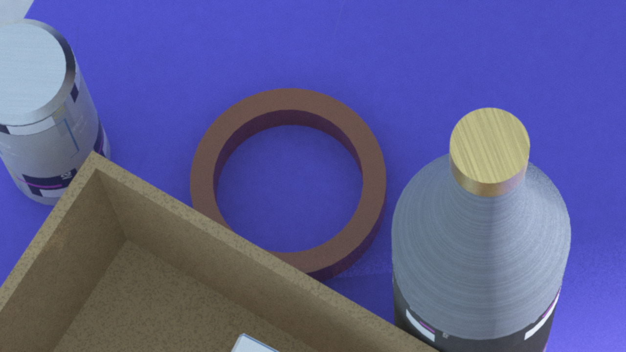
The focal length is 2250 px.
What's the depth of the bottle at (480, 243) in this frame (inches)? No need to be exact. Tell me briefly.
Around 36 inches.
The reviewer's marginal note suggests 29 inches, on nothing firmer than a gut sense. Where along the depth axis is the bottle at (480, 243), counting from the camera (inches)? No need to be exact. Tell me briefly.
About 36 inches.
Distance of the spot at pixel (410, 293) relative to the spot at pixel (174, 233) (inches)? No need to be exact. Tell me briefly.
Roughly 6 inches.
